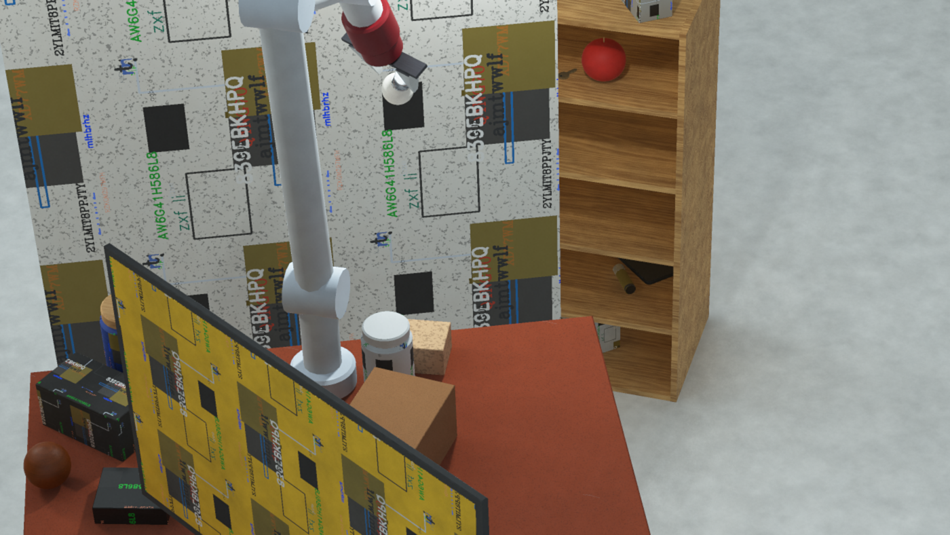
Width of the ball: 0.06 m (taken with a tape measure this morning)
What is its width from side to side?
0.06 m

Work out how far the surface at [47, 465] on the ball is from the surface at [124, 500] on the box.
0.11 m

